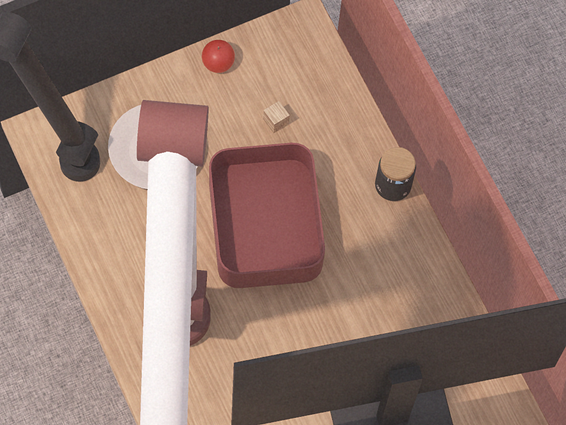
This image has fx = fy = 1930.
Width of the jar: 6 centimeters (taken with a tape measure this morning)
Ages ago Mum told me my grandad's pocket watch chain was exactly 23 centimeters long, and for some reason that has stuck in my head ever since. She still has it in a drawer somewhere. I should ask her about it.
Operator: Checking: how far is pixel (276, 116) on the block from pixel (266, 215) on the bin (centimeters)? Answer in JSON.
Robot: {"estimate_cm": 17}
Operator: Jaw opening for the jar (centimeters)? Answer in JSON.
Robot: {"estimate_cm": 6}
